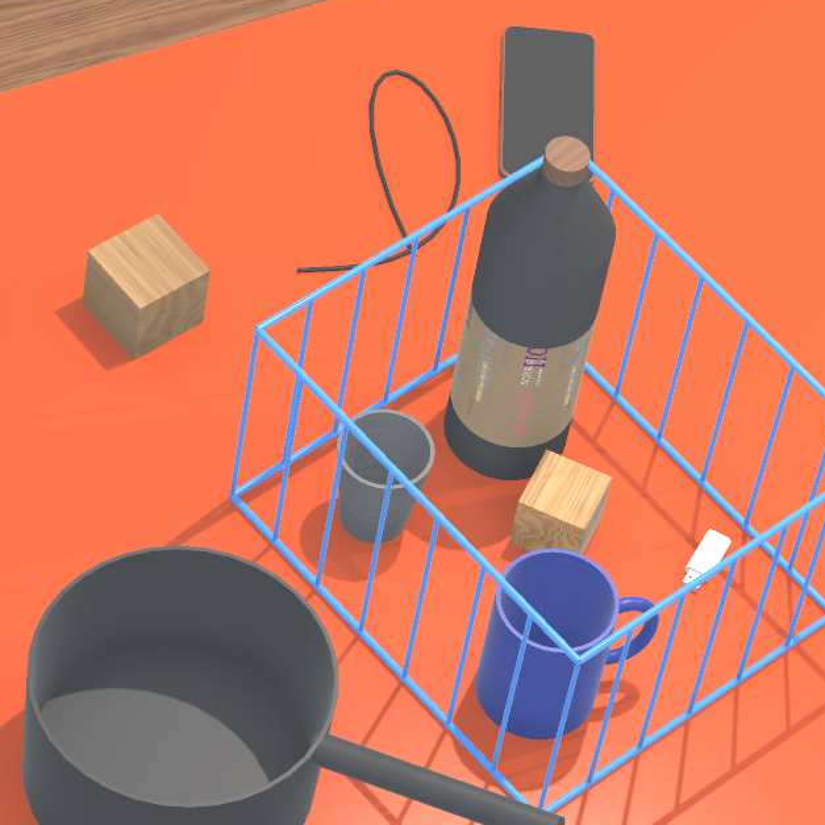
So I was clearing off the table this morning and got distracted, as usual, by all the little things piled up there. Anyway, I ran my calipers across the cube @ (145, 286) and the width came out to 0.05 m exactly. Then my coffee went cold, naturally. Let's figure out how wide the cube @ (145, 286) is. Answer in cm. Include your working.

True size ~ 5.0 cm (your figure)
So the width is 5.0 cm.
